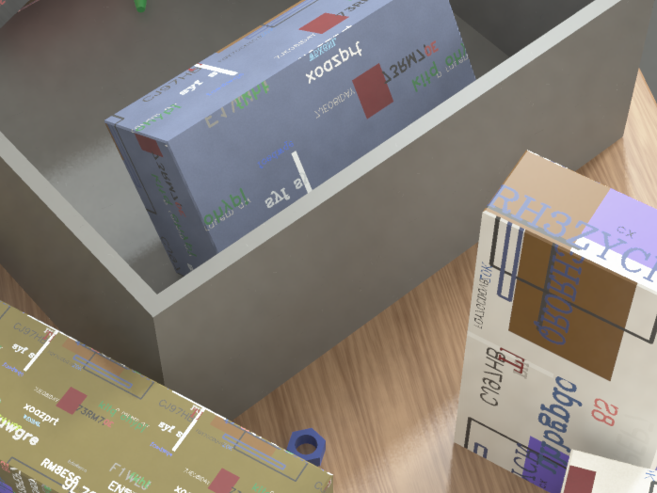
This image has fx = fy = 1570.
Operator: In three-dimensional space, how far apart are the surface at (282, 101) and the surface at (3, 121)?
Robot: 19.6 centimetres
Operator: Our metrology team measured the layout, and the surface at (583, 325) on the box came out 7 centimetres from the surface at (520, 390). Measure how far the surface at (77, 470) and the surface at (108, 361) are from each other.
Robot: 5.1 centimetres
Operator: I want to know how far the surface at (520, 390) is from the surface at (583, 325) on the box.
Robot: 7 centimetres
